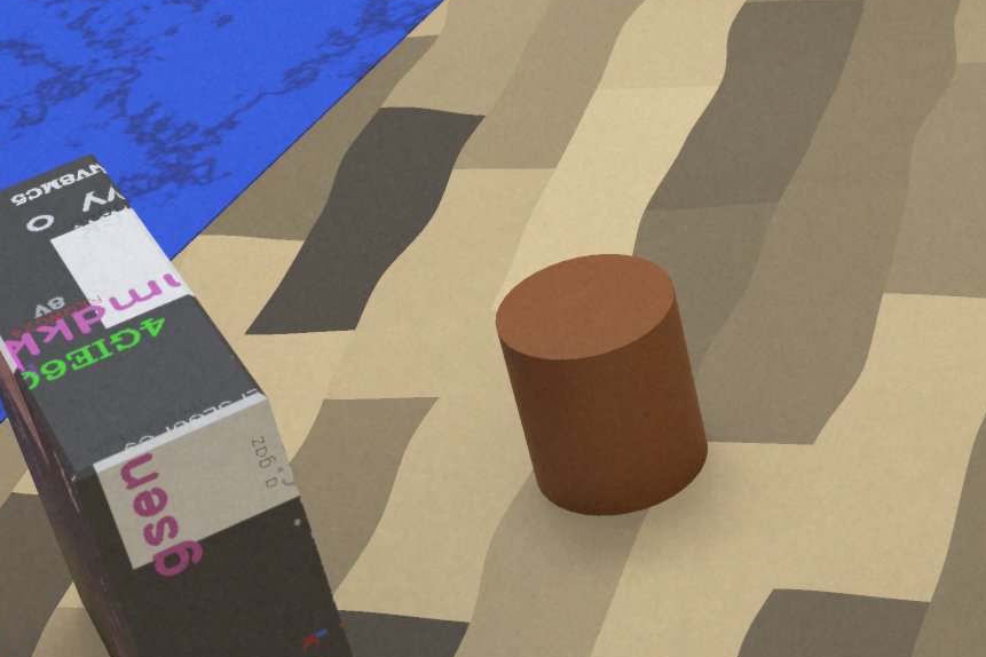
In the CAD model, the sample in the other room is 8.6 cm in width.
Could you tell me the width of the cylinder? 2.7 cm.
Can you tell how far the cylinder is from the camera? 38.1 cm.
